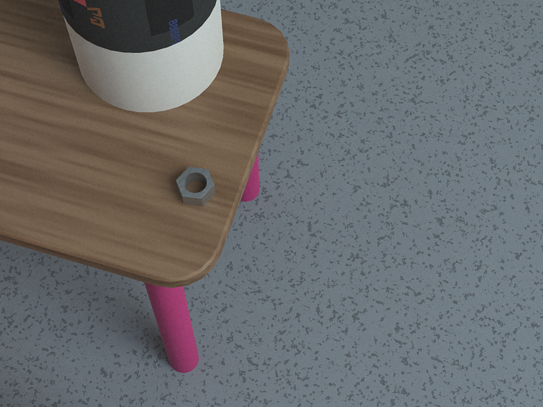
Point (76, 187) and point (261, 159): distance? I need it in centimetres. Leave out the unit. 17.7
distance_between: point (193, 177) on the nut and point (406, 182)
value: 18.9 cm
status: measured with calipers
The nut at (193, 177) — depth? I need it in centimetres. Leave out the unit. 36.3
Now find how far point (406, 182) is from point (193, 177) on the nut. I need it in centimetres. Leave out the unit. 18.9
